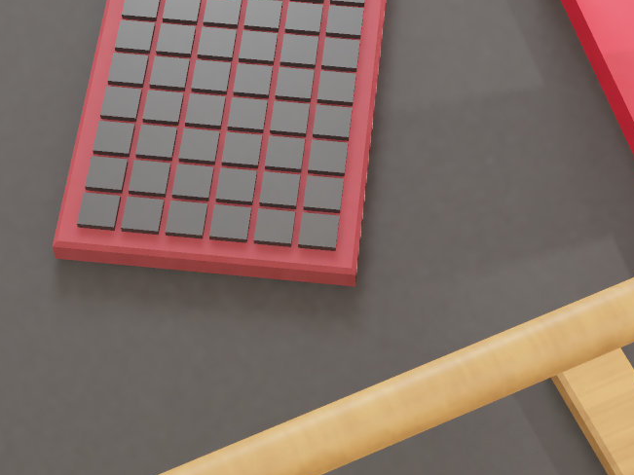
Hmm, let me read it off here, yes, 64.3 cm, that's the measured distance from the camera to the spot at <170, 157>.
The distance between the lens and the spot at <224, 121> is 65.5 cm.
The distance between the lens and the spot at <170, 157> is 64.3 cm.
